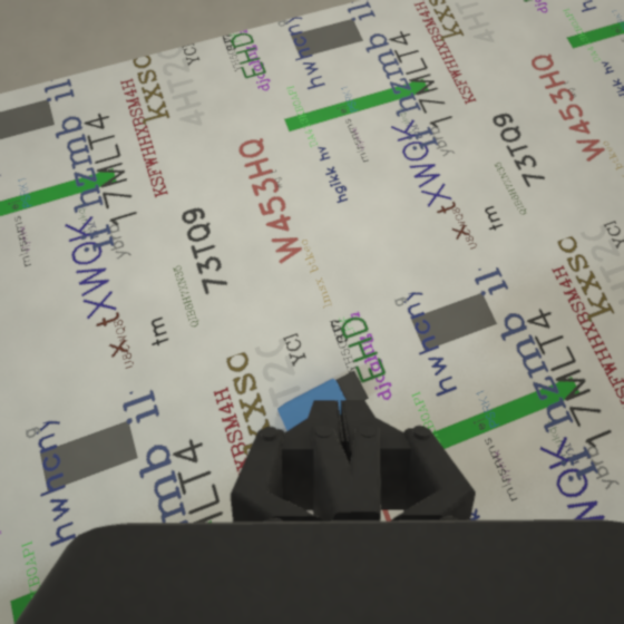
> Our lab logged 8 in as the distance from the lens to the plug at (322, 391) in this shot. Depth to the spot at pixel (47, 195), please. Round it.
9 in.
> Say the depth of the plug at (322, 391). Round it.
8 in.
